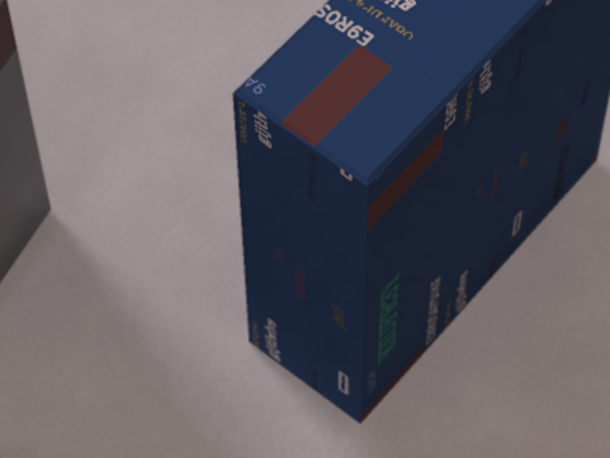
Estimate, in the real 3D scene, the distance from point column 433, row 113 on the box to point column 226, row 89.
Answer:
11.3 cm
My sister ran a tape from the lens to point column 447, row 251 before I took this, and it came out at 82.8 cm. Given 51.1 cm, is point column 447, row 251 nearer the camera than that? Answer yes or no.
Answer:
No
